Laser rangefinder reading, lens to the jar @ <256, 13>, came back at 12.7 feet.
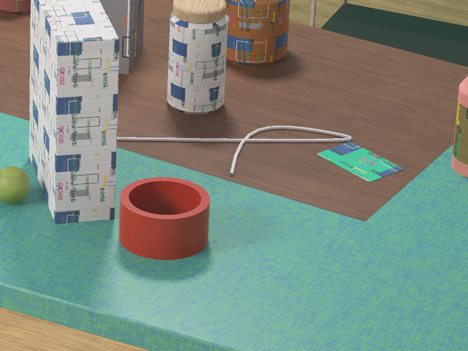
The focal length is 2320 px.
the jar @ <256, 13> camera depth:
12.7 feet
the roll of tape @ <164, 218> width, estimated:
0.4 feet
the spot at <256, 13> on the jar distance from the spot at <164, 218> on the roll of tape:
2.2 feet
